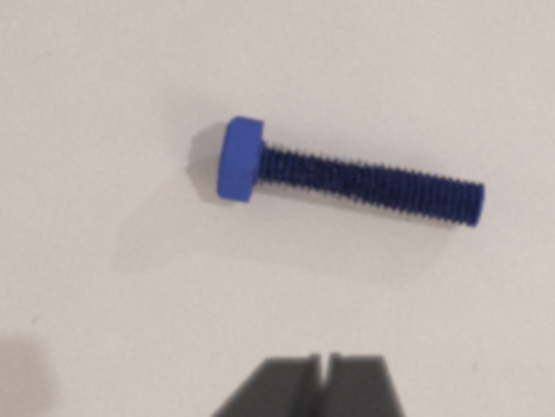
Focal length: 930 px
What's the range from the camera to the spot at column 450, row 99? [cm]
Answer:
24.5
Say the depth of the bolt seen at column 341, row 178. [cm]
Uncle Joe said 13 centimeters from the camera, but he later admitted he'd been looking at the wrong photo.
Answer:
22.5
